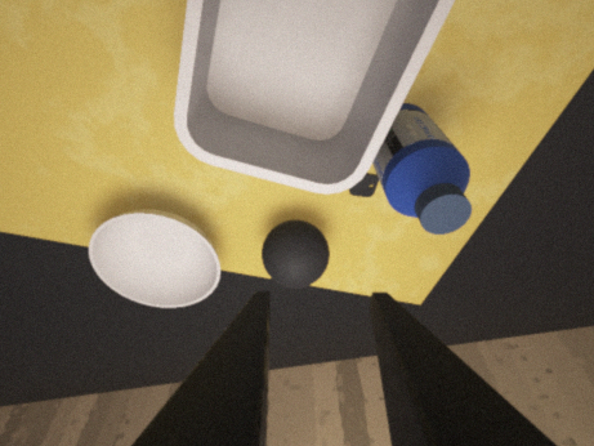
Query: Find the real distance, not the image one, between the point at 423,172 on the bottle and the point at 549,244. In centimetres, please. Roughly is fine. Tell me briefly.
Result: Somewhere around 26 centimetres.
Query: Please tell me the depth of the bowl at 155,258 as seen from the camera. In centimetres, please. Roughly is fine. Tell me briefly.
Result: About 39 centimetres.
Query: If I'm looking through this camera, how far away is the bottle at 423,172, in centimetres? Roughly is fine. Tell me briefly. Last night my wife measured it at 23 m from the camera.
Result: That 23 m doesn't fit this picture. I'd estimate 23 centimetres.
